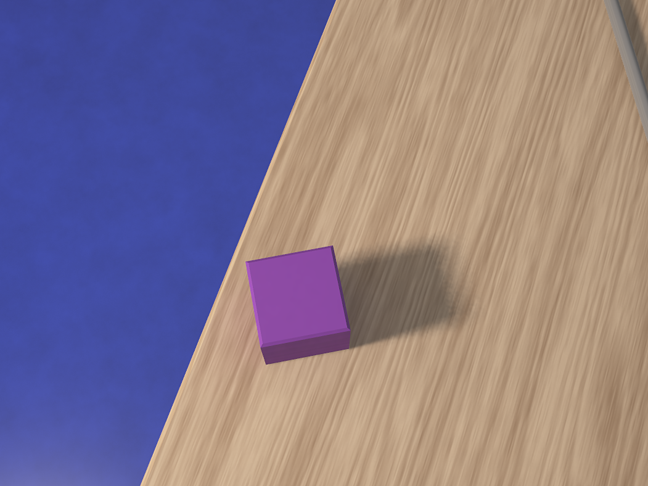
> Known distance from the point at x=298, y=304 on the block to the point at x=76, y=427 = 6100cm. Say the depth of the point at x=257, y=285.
I'd say 31.1cm.
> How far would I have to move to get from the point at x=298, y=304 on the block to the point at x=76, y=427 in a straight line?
It looks closer to 95.2cm, so I'd double-check that 6100cm.
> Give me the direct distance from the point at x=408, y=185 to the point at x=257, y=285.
About 7.9cm apart.
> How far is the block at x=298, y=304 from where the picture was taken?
Approximately 30.9cm.
